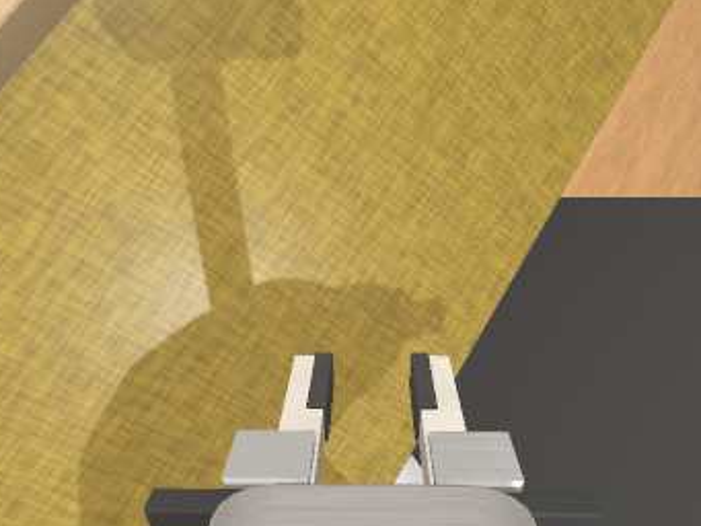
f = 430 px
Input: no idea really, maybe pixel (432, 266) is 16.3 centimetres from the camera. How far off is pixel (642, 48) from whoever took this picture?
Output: About 23.6 centimetres
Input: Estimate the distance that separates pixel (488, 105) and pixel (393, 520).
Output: About 18.7 centimetres
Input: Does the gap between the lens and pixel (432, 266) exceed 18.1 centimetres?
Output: Yes
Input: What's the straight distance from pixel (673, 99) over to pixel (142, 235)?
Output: About 162.6 centimetres
